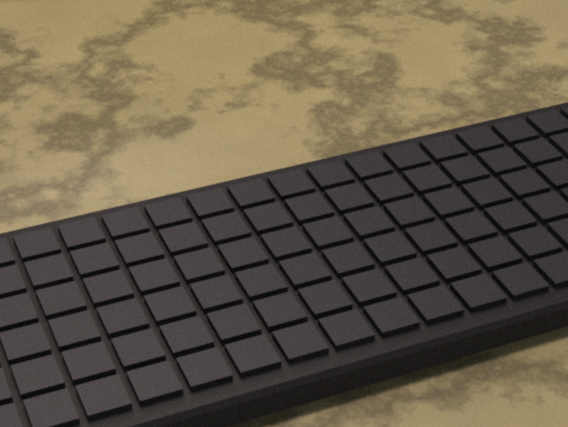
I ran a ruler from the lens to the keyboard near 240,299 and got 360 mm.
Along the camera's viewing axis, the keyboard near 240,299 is 360 mm out.
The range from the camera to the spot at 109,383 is 331 mm.
